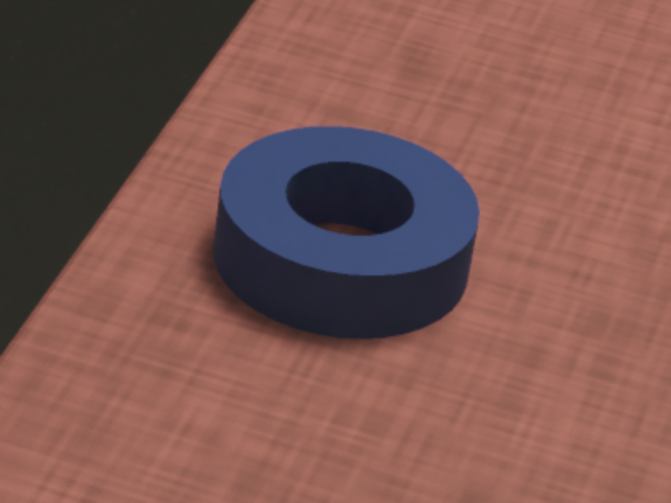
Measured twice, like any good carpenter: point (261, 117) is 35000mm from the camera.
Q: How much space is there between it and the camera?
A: That 35000mm doesn't fit this picture. I'd estimate 778mm.
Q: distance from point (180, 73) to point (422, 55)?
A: 1321mm
